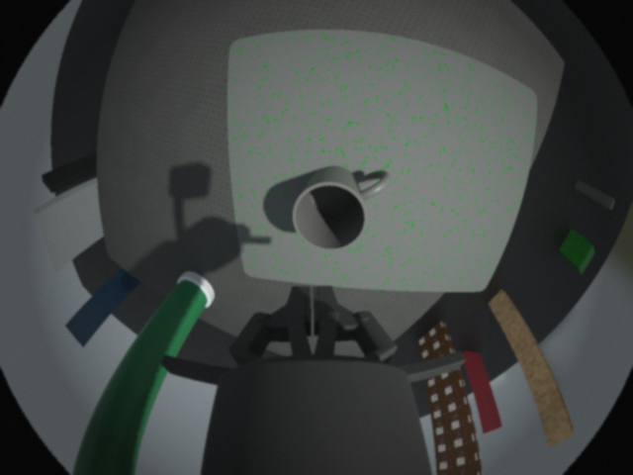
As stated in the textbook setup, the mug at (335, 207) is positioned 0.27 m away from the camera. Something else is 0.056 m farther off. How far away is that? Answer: 0.326 m.
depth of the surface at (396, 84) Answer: 0.19 m.
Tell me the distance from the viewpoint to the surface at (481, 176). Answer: 0.223 m.
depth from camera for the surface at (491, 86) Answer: 0.16 m.
